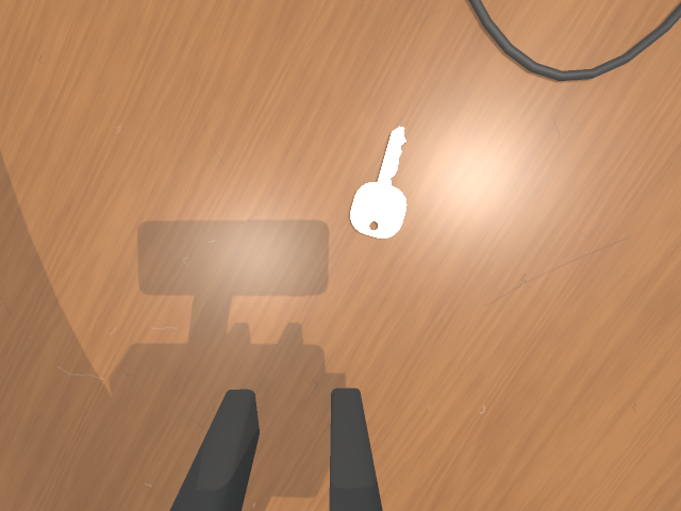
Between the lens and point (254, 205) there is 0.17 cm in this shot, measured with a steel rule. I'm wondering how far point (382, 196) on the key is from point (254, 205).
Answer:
~0.059 m.
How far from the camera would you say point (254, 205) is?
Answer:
About 0.175 m, going by the photo. Is 0.17 cm a typo?
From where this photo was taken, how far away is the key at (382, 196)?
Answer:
~0.166 m.
